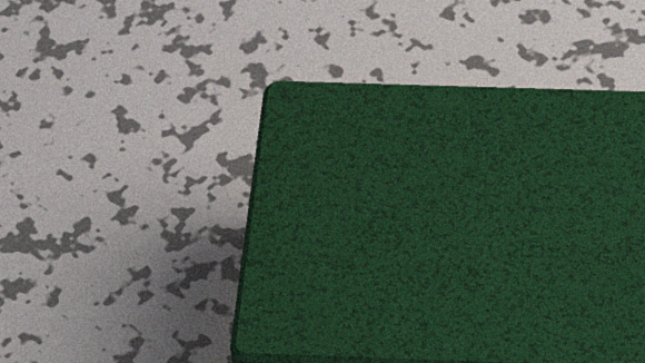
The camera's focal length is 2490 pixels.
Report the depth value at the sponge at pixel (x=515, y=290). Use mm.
397 mm

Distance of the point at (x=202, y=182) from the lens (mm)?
465 mm

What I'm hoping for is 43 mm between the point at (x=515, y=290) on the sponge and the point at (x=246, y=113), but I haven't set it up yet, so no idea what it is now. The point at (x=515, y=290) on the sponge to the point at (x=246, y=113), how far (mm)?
94 mm

